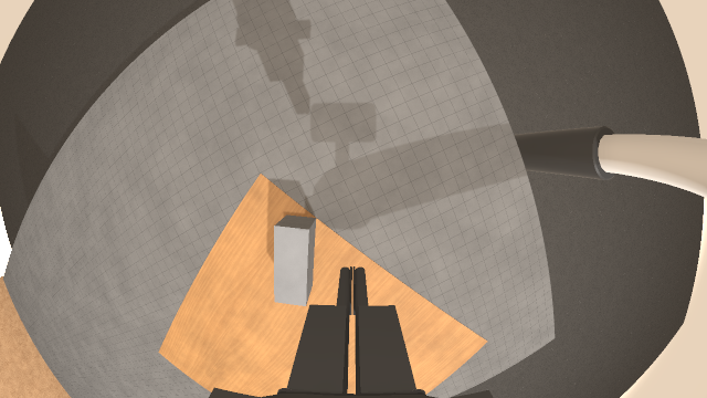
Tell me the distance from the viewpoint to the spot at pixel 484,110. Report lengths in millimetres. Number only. 306
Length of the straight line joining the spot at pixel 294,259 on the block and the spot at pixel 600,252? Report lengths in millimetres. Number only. 2188
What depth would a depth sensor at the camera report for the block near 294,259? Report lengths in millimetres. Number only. 276
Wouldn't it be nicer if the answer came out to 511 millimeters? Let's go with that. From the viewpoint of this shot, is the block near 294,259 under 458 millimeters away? yes
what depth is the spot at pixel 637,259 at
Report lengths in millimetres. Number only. 1367
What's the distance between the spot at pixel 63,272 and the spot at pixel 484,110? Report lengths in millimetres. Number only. 917
